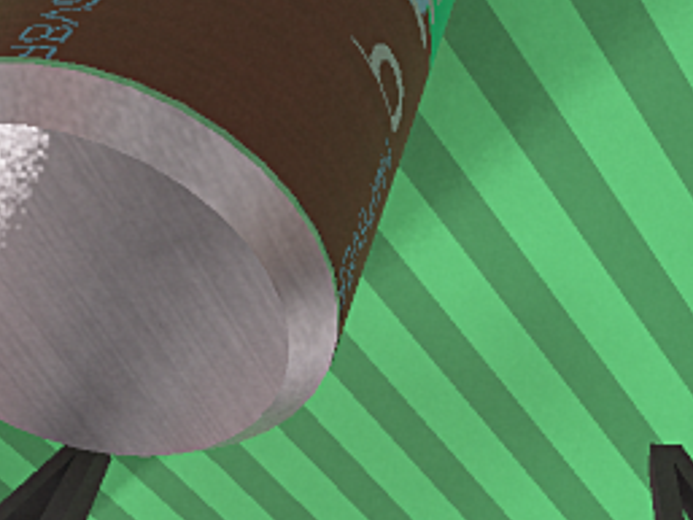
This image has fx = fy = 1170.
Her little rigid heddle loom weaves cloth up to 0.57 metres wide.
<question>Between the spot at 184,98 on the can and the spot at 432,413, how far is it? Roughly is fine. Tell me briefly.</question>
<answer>Around 0.23 metres, point to point.</answer>
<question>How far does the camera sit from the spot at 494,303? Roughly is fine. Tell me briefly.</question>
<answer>Close to 0.29 metres.</answer>
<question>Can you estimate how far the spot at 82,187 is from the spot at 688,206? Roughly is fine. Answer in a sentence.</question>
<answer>The distance is about 0.18 metres.</answer>
